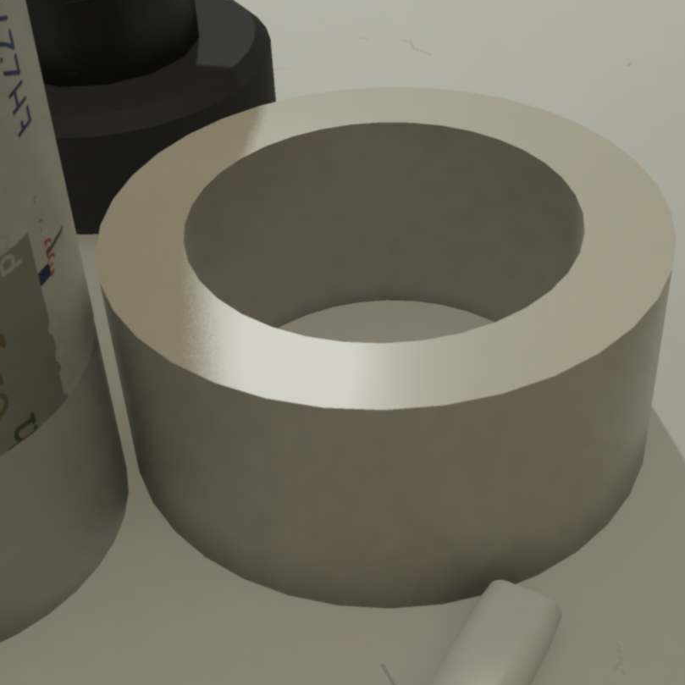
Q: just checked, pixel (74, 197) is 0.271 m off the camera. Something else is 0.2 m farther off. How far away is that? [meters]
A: 0.471 m.
